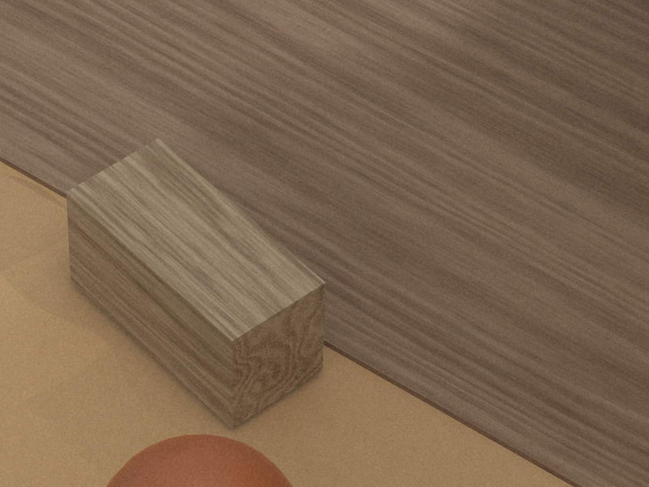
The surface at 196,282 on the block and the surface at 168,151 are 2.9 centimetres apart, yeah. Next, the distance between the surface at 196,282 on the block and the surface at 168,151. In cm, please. I get 2.9 centimetres.
